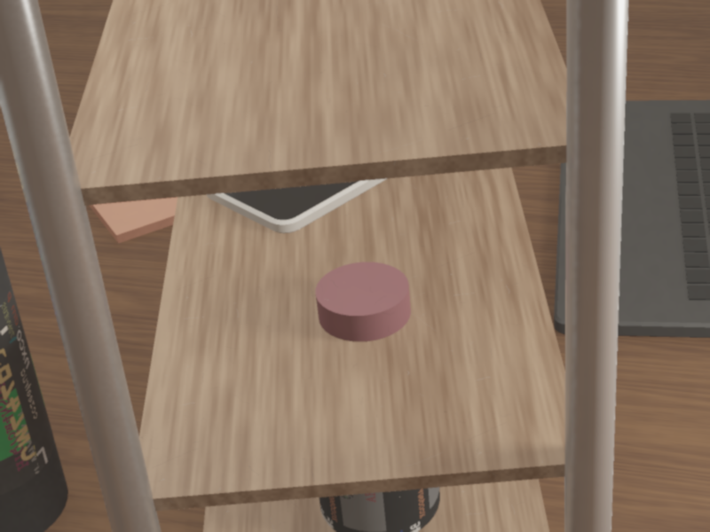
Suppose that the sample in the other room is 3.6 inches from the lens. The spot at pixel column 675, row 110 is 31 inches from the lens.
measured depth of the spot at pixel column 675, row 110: 31 inches
